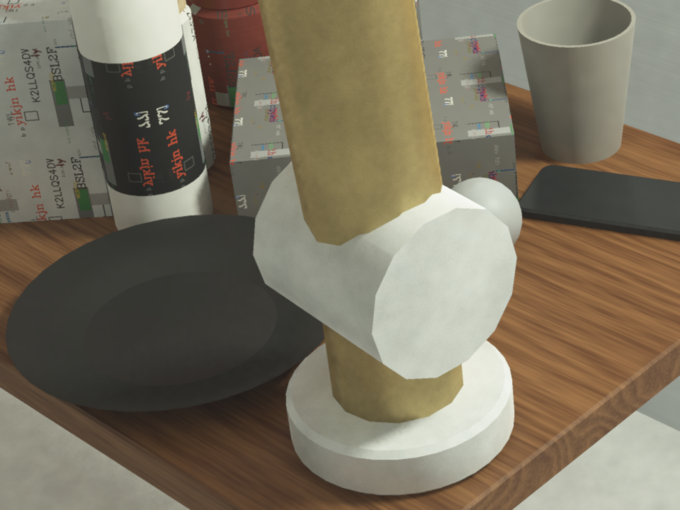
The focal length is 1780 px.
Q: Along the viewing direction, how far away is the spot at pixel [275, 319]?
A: 123.6 centimetres
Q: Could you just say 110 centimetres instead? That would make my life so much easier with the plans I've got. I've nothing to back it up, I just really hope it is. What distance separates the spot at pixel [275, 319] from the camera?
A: 123.6 centimetres
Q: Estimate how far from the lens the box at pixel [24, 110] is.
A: 133.6 centimetres
